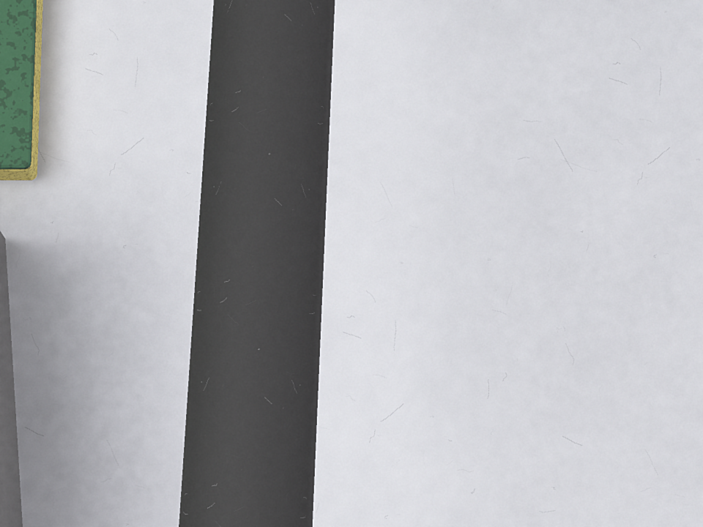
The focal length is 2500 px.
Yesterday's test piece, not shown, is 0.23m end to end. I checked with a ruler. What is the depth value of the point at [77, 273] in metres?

About 1.255m.

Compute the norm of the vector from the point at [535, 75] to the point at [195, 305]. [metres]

About 0.456m.

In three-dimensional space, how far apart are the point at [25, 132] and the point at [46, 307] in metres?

About 0.088m.

